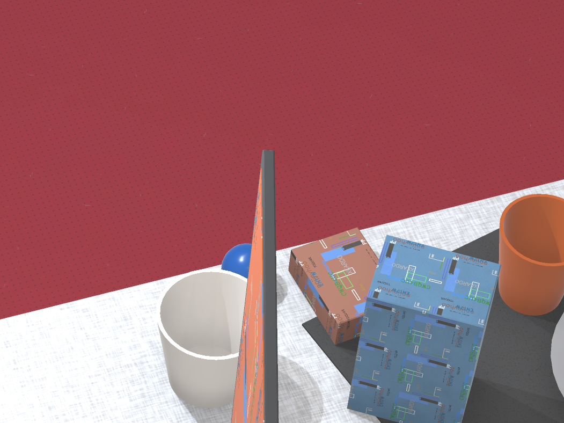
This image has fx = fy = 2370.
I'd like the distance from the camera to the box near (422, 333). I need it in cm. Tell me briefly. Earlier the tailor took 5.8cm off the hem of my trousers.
It's about 181 cm away.
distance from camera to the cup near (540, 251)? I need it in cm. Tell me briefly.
It's 201 cm away.
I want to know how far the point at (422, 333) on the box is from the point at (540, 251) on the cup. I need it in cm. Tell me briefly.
Roughly 23 cm in a straight line.
